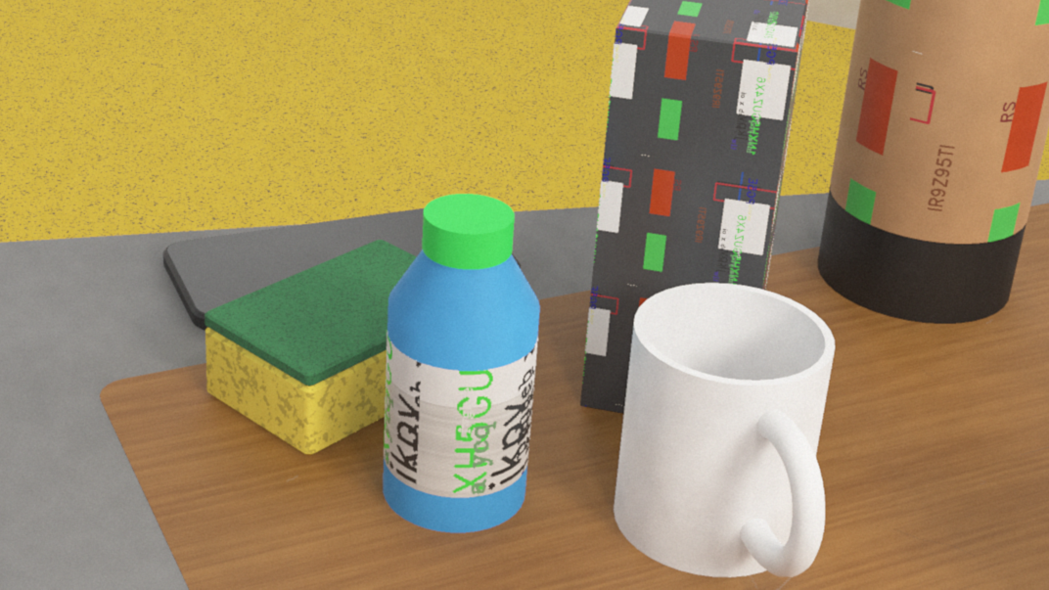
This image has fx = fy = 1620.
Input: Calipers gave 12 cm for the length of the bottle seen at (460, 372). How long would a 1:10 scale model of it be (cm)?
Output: Going by the figure you gave, it's 1.2 cm.
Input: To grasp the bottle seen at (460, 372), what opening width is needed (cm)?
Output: 5.1 cm wide.
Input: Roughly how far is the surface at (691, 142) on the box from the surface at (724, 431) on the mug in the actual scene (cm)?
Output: I get 11.3 cm.
